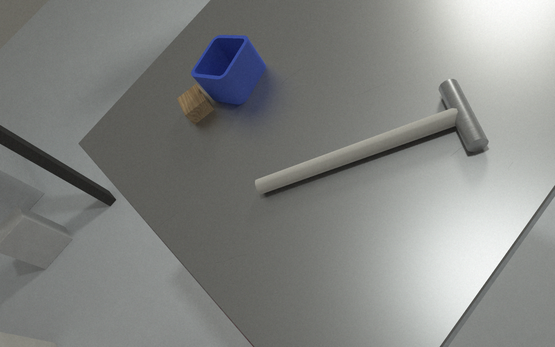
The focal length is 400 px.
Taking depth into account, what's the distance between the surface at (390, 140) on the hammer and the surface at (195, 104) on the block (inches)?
15.9 inches
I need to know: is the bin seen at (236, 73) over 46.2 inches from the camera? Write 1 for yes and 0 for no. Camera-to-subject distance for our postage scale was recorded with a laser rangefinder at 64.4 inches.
0
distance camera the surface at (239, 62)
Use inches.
29.2 inches
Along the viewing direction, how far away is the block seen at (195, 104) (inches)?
31.3 inches
